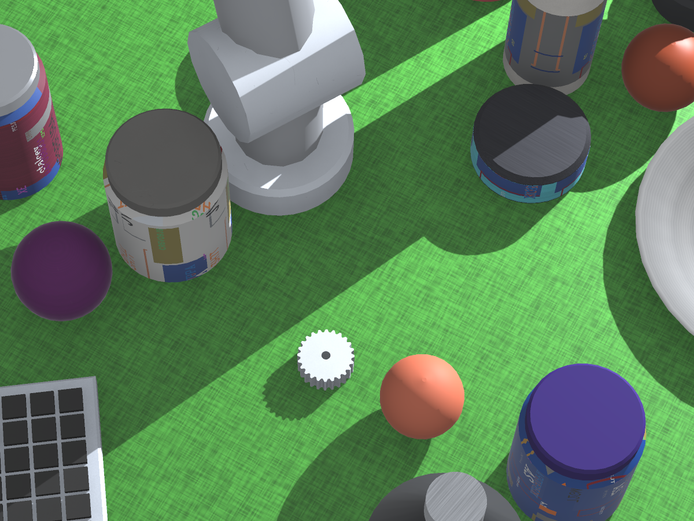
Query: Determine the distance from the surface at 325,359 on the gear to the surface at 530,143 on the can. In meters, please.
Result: About 0.218 m
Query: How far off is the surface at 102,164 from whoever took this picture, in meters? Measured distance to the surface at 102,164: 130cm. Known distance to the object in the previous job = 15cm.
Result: 1.3 m
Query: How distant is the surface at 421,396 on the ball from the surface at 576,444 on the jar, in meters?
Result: About 0.115 m
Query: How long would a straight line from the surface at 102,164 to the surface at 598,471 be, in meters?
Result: About 0.432 m
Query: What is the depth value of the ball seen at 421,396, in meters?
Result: About 1.165 m
